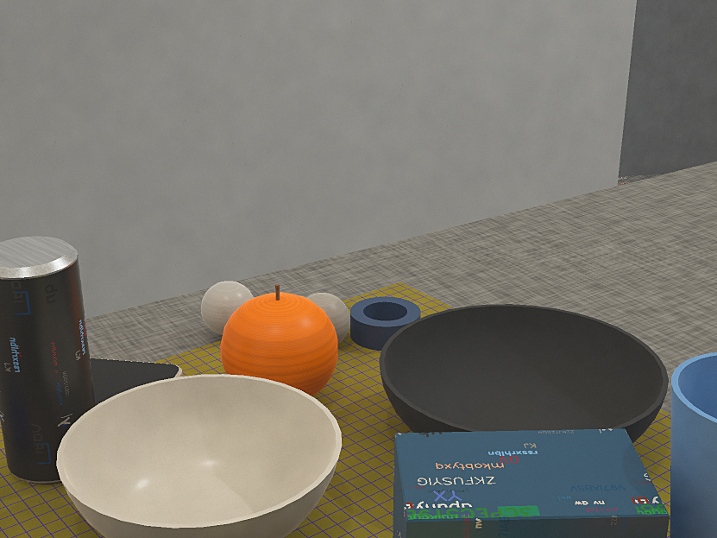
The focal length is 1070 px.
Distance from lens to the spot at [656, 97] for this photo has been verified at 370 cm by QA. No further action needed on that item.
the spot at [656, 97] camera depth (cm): 370
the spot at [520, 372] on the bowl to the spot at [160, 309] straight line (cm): 32.7
